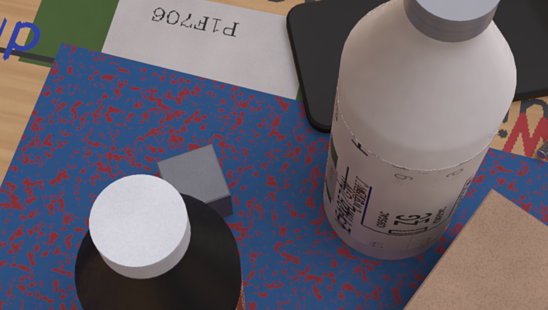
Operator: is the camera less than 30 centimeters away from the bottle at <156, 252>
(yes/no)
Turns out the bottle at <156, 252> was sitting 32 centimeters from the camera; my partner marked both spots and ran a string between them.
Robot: no
